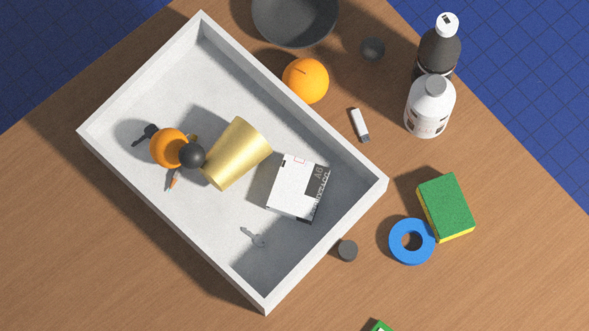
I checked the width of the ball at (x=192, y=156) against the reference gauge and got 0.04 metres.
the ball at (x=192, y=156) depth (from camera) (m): 1.91
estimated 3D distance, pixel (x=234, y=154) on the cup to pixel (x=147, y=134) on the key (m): 0.16
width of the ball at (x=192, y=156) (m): 0.04
